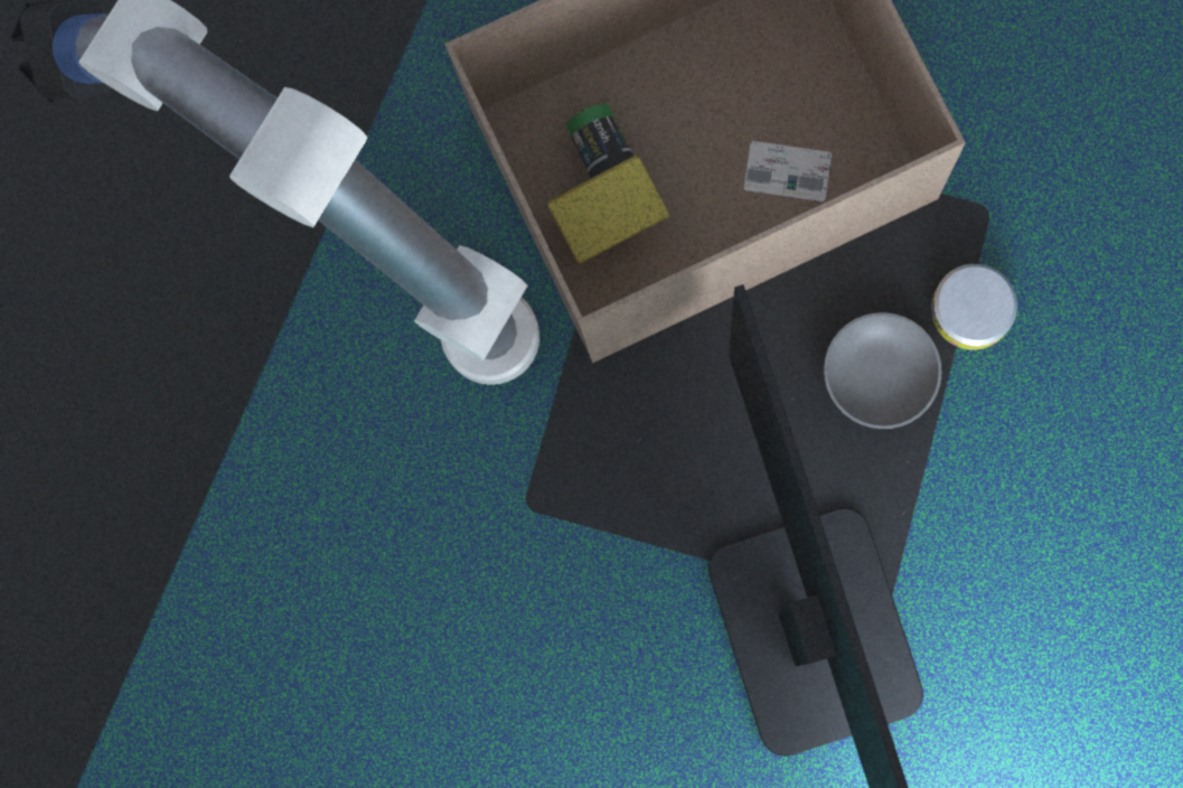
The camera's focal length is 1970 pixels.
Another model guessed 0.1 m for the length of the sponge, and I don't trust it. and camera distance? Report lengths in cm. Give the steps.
Actual size: about 10.3 cm
Opposite edges: (561, 233), (653, 185)
Size in pixels = sqrt((653 - 561)^2 + (233 - 185)^2) = 104 px
Distance from the camera = focal length * actual size / size in pixels = 1970 * 10.3 / 104 = 195.1 cm
